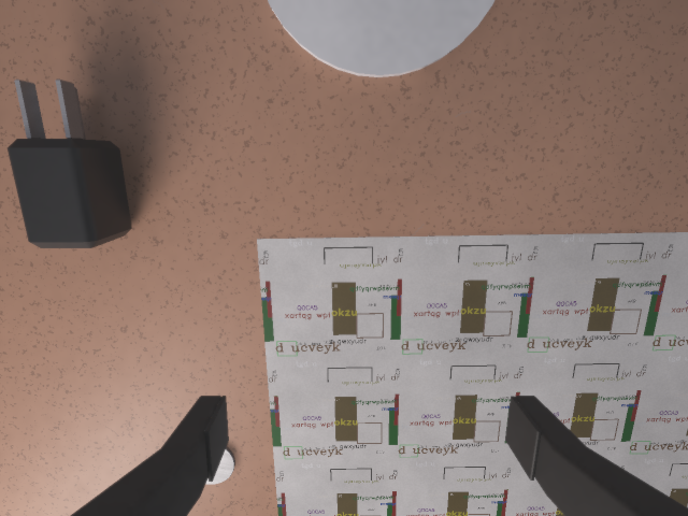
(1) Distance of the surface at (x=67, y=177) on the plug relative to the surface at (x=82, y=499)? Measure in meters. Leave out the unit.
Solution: 0.166
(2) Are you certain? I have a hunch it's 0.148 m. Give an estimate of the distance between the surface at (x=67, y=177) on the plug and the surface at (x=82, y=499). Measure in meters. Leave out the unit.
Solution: 0.166
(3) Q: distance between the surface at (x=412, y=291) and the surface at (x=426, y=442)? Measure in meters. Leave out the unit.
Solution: 0.076
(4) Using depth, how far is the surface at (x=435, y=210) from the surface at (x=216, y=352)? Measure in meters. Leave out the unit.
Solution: 0.112
